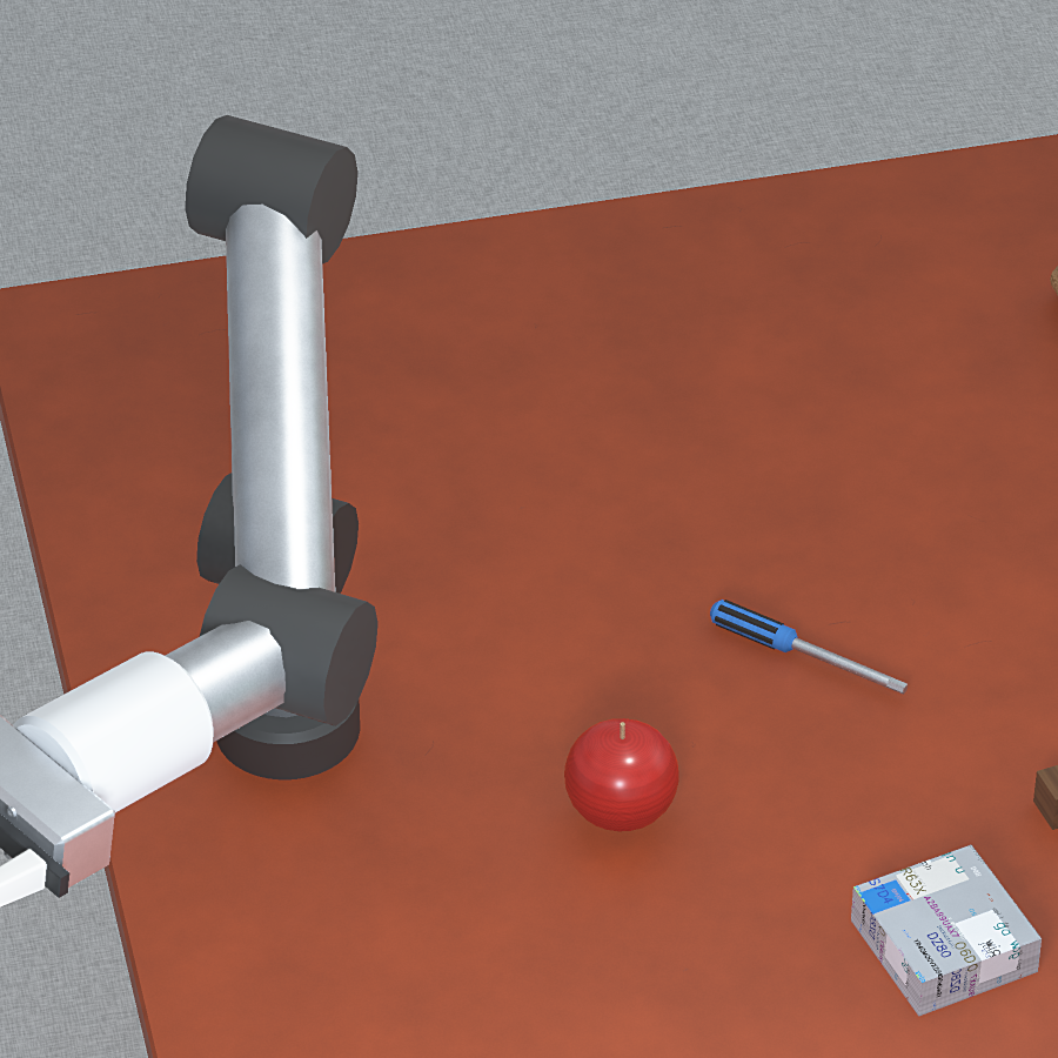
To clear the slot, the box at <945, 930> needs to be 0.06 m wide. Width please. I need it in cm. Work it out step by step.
Distance from the camera ~ 227.1 cm
Endpoints: (875, 955), (1014, 903)
Size in the image = sqrt((1014 - 875)**2 + (955 - 903)**2) = 148 px
Focal length ~ 4410 px
Actual size = distance from the camera * size in the image / focal length = 227.1 * 148 / 4410 = 7.6 cm
